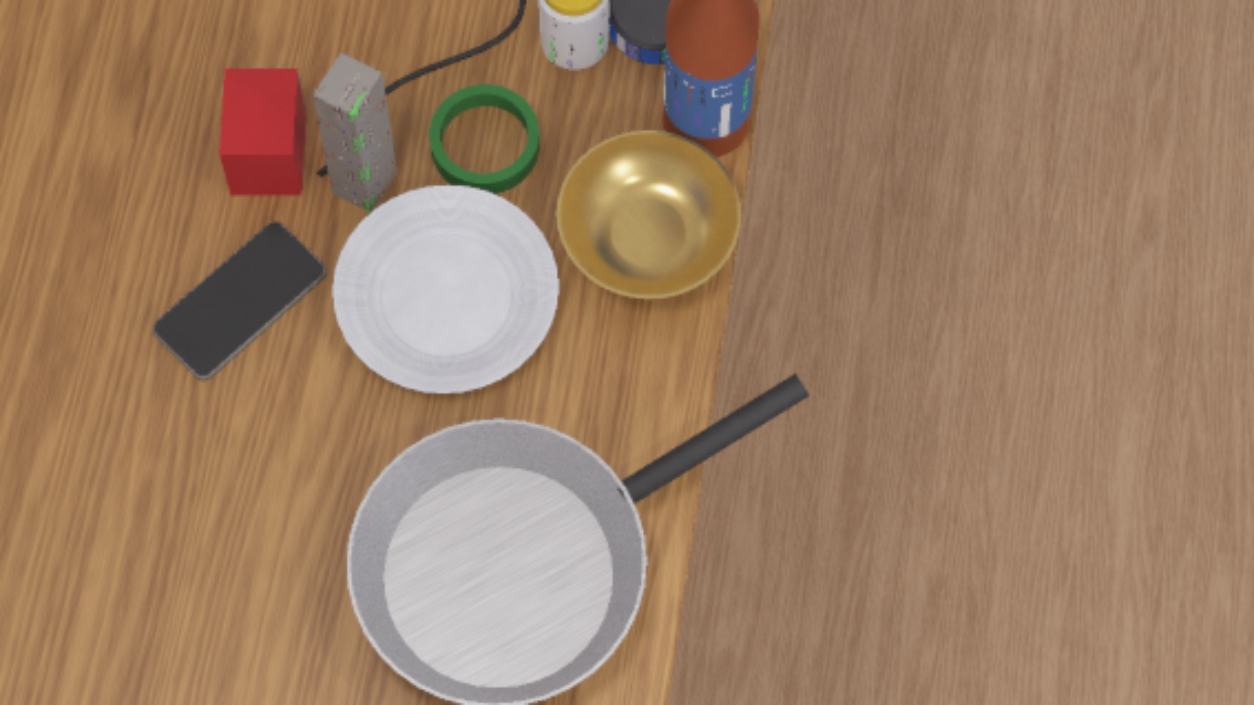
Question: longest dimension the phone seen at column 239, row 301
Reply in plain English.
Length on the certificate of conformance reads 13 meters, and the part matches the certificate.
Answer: About 0.14 meters, going by the photo. Is 13 meters a typo?

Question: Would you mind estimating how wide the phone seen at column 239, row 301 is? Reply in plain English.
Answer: Around 0.07 meters across.

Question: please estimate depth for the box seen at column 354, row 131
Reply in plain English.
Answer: About 2.41 meters from the camera.

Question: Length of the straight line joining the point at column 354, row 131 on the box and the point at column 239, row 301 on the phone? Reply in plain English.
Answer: Estimated: 0.21 meters.

